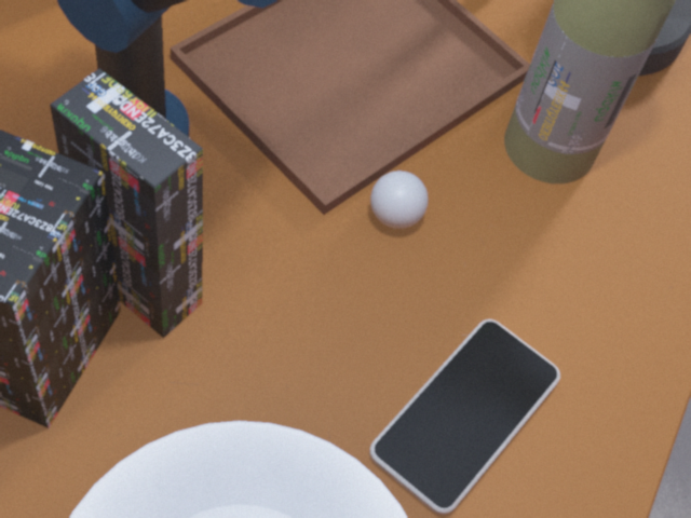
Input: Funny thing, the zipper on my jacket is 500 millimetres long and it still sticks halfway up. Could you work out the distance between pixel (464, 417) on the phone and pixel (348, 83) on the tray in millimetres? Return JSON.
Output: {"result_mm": 304}
